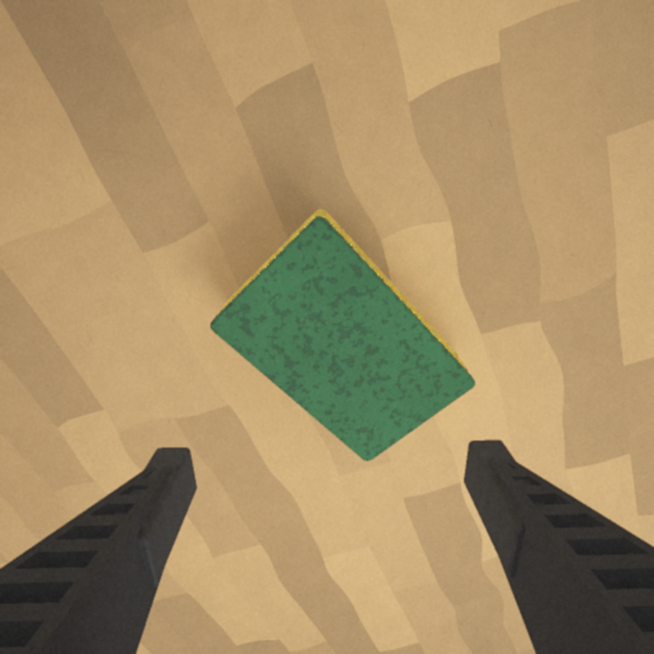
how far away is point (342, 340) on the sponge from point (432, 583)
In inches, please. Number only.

8.5

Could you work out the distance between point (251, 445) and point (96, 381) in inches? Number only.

3.6

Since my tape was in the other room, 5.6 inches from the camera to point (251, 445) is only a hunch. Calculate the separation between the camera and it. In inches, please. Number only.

8.7

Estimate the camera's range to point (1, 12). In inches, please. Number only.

5.6

